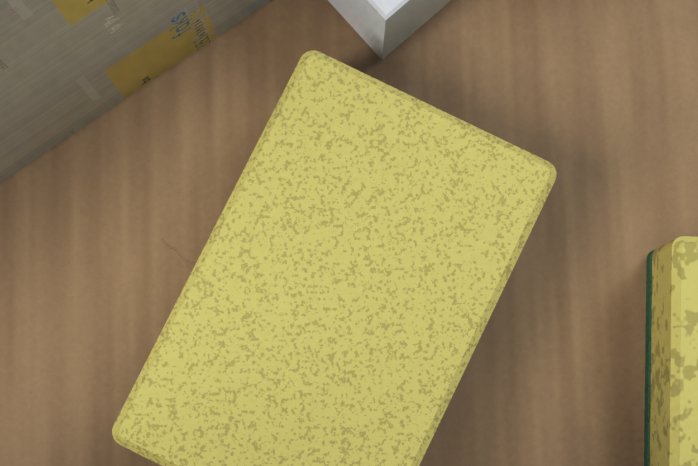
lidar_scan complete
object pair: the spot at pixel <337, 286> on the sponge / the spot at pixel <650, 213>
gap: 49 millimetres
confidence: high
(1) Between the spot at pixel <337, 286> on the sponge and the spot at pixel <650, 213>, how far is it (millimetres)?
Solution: 49 millimetres
